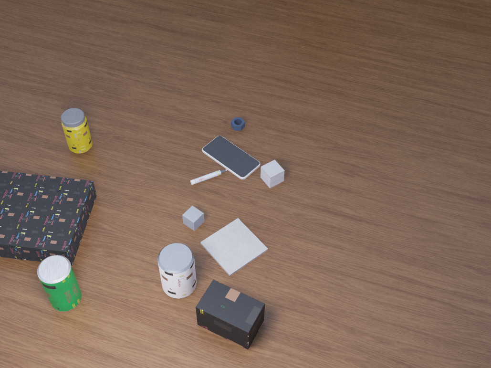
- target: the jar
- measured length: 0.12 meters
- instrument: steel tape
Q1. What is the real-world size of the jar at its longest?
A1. 0.12 meters

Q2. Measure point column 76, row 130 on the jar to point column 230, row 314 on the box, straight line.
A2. 0.64 meters

